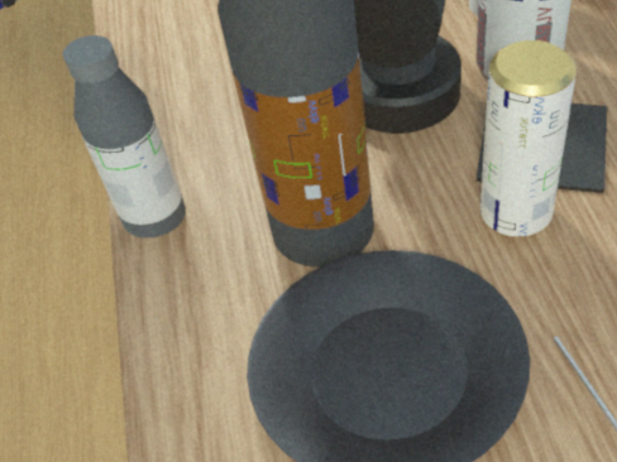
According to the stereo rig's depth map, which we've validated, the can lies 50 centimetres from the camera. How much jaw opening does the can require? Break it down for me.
Distance from the camera = 50.0 cm (your figure)
Edge pixels: (486, 133), (562, 144)
Span in the image = √((562 − 486)² + (144 − 133)²) = 77 px
Focal length ≈ 820 px
Actual span = distance from the camera × span in the image / focal length = 50.0 × 77 / 820 = 4.7 cm
